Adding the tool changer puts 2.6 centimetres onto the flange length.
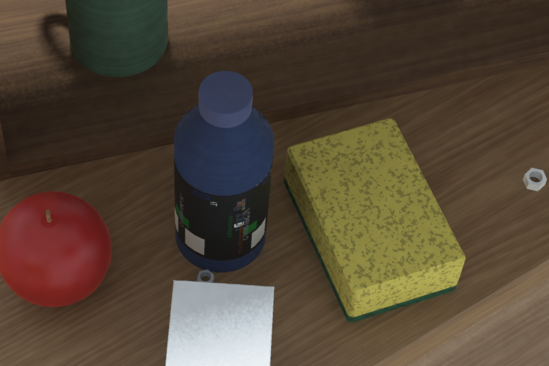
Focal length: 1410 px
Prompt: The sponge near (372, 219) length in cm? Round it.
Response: 12 centimetres

